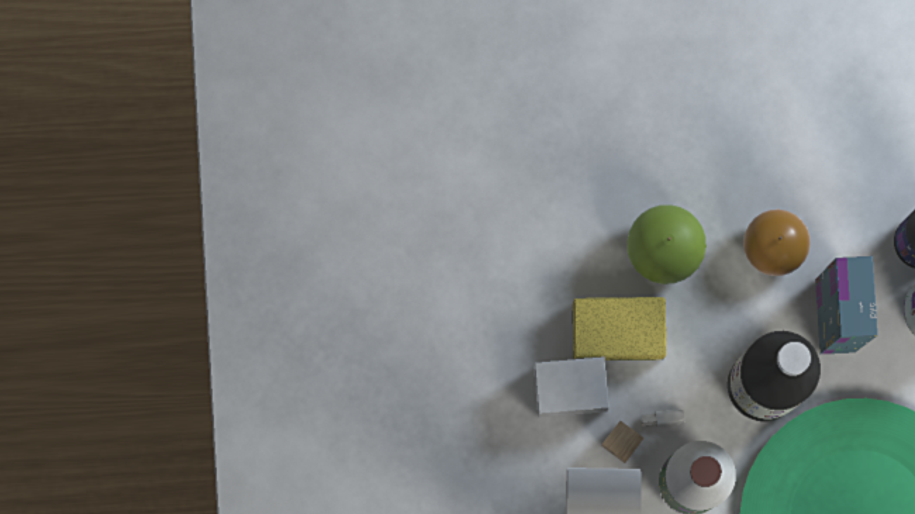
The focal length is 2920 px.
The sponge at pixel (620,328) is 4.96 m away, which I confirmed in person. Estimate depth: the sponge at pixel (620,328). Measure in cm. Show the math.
Depth = 496.0 cm (from the question)
Answer: 496.0 cm
